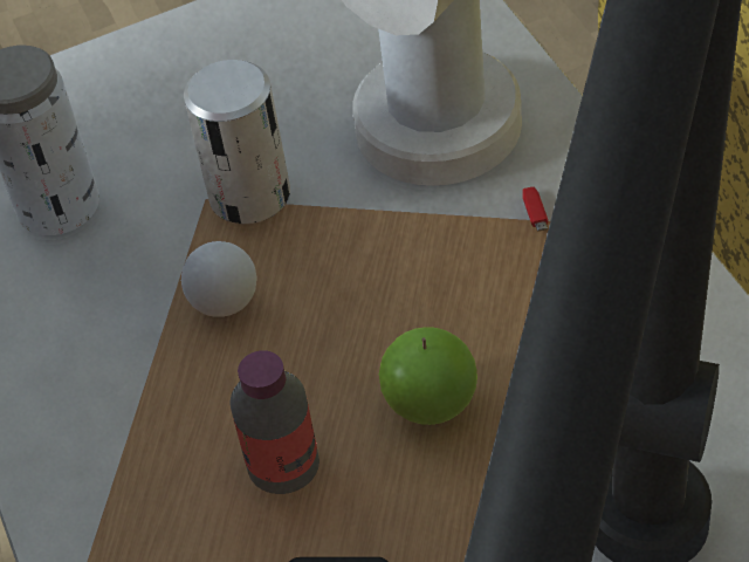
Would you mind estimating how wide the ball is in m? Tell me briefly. roughly 0.055m
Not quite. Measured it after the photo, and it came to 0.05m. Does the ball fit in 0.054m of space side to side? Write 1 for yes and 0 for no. 1
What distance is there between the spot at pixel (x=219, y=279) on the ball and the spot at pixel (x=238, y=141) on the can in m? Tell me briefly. 0.097m
